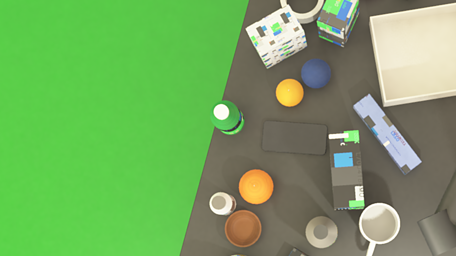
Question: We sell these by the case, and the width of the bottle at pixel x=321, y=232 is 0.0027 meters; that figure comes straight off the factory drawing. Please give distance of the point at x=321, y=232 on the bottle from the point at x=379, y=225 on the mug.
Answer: Around 0.21 meters.

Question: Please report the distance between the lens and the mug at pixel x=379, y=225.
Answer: Around 2.03 meters.

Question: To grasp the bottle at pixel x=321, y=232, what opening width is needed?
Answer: That 0.0027 meters doesn't fit this picture. I'd estimate 0.06 meters.

